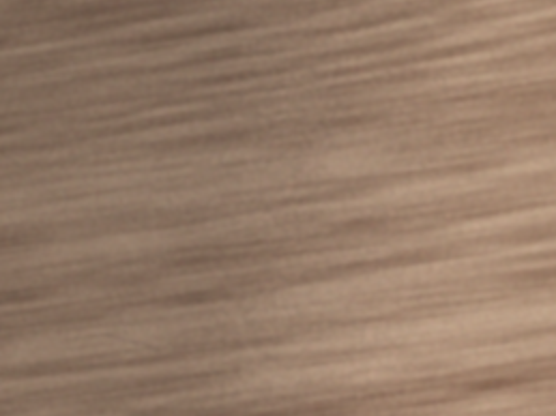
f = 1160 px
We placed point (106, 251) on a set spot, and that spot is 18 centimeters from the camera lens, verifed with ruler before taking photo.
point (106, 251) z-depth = 18 centimeters
